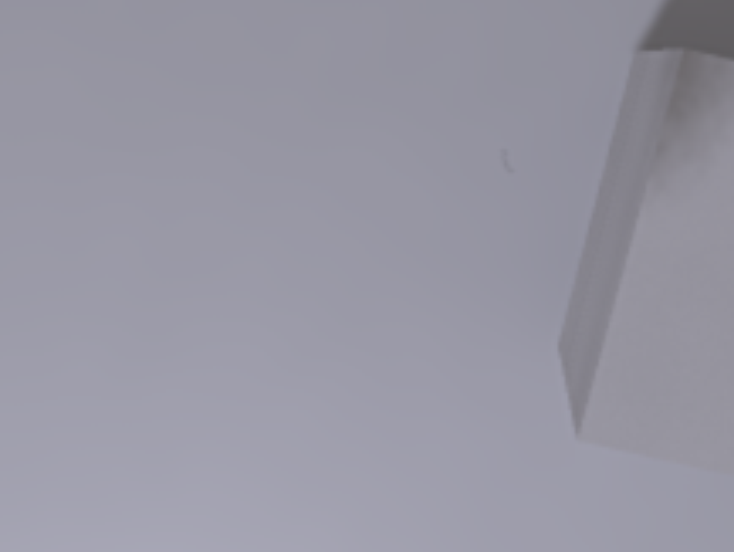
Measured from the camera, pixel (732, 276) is 14.2 cm away.
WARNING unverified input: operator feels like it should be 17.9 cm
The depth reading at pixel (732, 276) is 14.2 cm.
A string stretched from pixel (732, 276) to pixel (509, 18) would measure 6.9 cm.
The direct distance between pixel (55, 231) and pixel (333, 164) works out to 5.2 cm.
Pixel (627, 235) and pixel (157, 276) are 9.4 cm apart.
